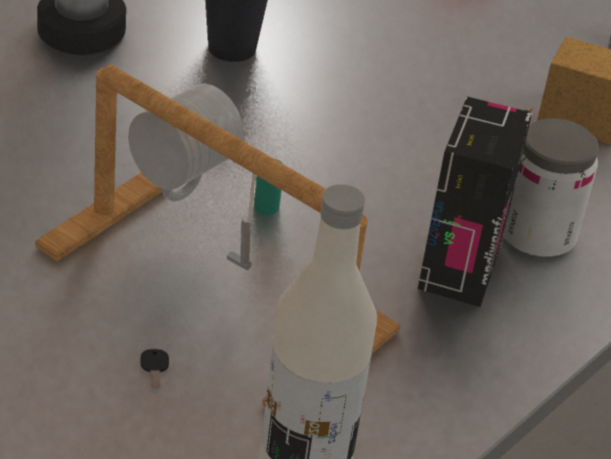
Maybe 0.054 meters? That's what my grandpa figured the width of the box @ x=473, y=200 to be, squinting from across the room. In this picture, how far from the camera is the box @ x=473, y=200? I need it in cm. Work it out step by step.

Physical size ~ 6.4 cm
Opposite edges: (436, 192), (508, 210)
Apparent size = sqrt((508 - 436)**2 + (210 - 192)**2) = 74 px
Focal length ~ 1550 px
Depth = focal length * physical size / apparent size = 1550 * 6.4 / 74 = 134.1 cm
